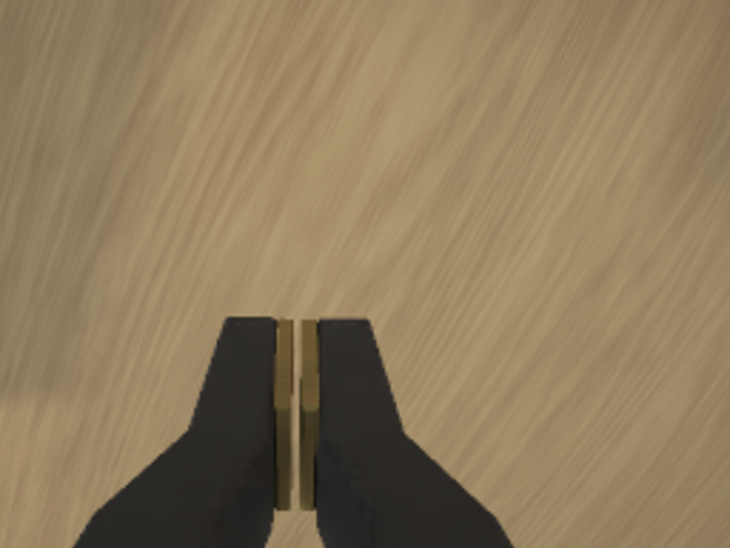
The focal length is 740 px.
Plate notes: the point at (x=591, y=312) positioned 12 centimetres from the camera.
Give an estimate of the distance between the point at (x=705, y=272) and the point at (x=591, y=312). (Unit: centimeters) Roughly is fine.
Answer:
It comes to 2 centimetres.
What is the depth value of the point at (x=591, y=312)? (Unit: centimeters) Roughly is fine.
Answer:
The camera is 12 centimetres from the point at (x=591, y=312).
